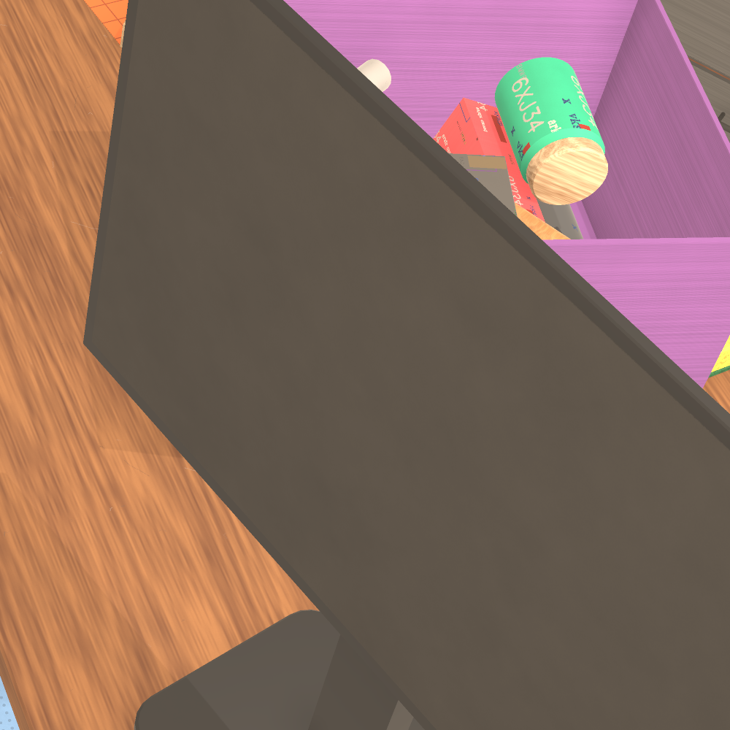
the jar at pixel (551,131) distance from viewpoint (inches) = 56
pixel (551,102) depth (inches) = 57
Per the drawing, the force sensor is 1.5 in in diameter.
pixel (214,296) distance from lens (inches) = 43
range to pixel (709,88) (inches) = 126
